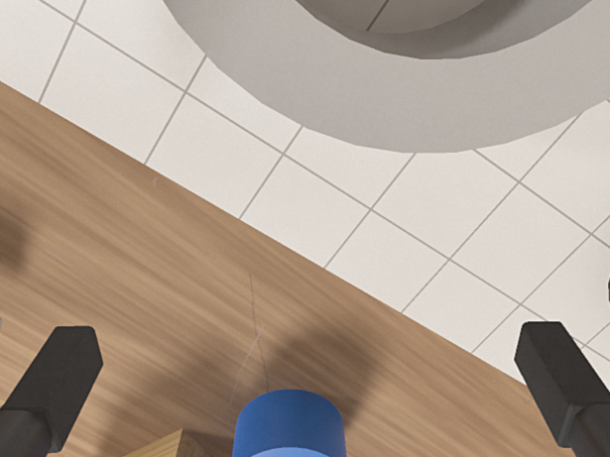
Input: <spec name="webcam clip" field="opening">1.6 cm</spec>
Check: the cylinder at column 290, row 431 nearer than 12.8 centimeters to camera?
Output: no
